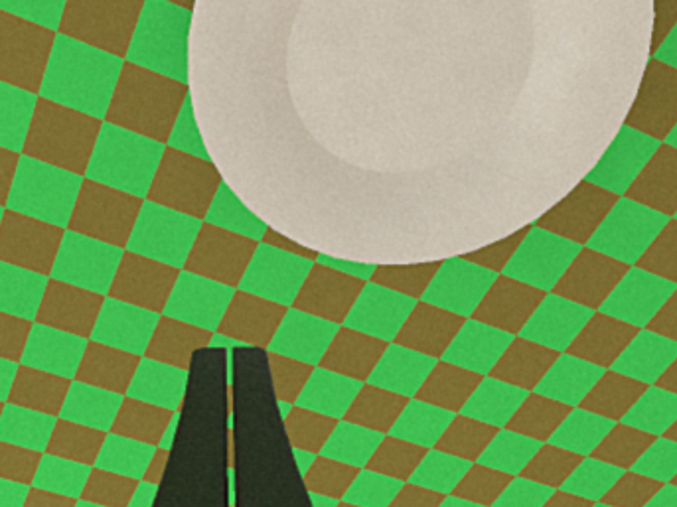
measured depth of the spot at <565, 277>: 0.308 m
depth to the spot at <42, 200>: 0.255 m
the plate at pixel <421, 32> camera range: 0.239 m
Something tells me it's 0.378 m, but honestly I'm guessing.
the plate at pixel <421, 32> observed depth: 0.239 m
